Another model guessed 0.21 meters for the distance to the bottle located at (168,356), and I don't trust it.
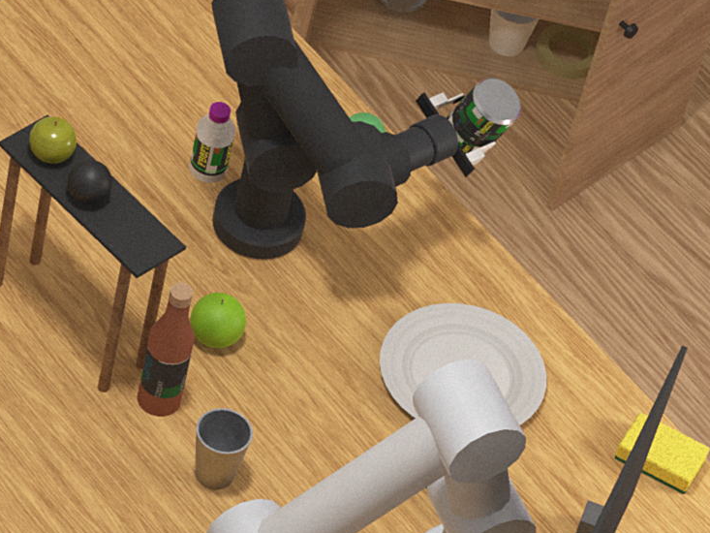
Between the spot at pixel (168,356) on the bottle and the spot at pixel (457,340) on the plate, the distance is 0.48 meters.
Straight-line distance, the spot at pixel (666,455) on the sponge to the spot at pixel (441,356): 0.35 meters.
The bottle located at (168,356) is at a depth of 5.16 meters.
